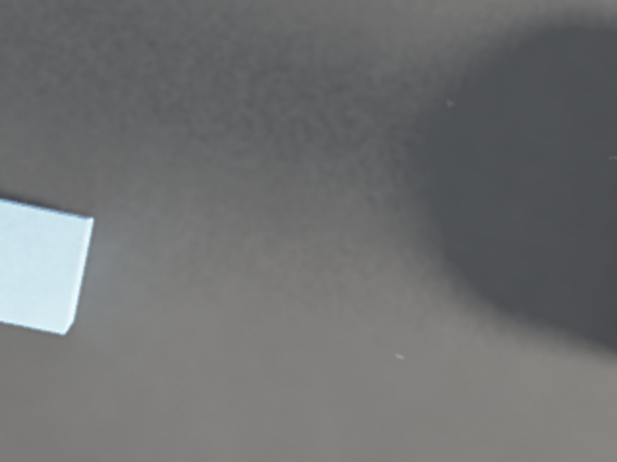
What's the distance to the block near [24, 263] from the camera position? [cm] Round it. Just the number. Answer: 22
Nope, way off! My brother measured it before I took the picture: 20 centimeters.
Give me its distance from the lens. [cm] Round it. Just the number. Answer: 20
